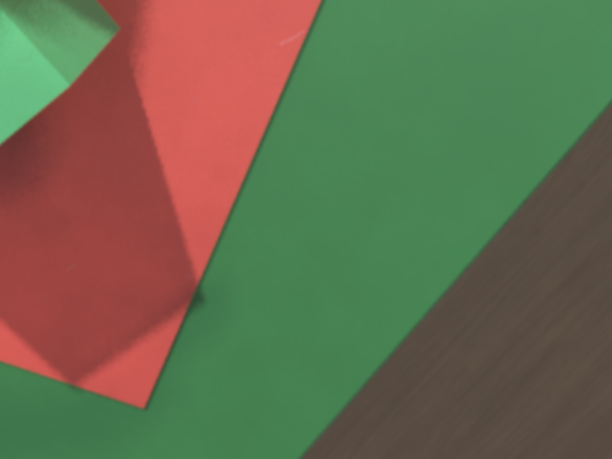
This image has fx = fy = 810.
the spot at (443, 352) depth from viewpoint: 101 cm
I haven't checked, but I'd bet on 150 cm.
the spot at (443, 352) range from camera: 101 cm
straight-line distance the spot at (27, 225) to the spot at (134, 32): 7 cm
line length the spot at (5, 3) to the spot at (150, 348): 14 cm
